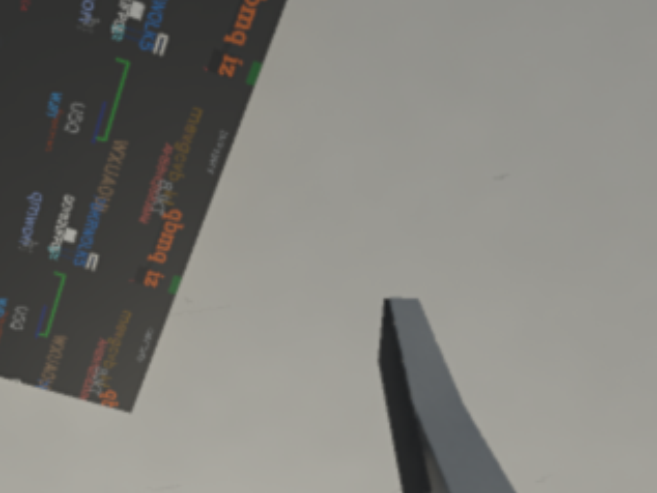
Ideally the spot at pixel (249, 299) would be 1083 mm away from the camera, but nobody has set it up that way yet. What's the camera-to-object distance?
The spot at pixel (249, 299) sits about 308 mm away.
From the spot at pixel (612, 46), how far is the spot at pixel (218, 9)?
Around 120 mm.
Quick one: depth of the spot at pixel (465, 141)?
It's roughly 278 mm from the lens.
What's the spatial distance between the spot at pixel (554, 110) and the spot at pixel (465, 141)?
29 mm or so.
